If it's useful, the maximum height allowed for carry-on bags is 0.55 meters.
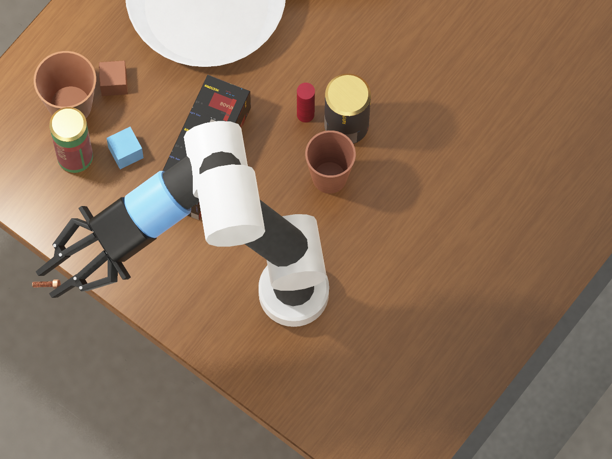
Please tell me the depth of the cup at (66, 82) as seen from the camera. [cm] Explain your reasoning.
Physical size ≈ 9.1 cm
Endpoints: (34, 81), (95, 85)
Size in the image = √((95 − 34)² + (85 − 81)²) = 61 px
Focal length ≈ 2570 px
Depth = focal length × physical size / size in the image = 2570 × 9.1 / 61 = 383.4 cm
